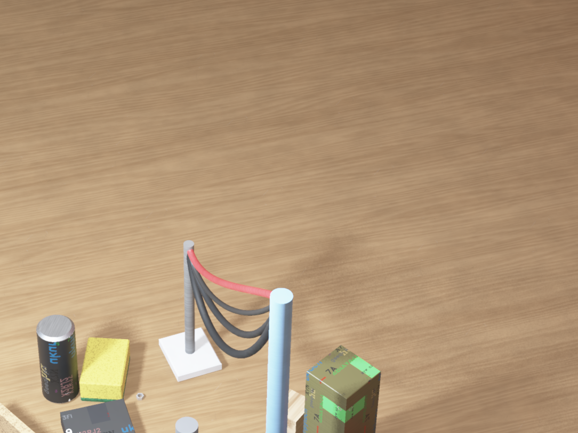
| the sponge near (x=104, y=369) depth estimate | 8 feet |
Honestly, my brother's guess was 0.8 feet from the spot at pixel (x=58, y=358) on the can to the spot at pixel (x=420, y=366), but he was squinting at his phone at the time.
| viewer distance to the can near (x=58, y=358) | 7.8 feet |
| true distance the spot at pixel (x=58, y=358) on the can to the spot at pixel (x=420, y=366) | 1.8 feet |
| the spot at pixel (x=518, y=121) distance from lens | 9.8 feet |
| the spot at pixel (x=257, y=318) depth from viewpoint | 8.5 feet |
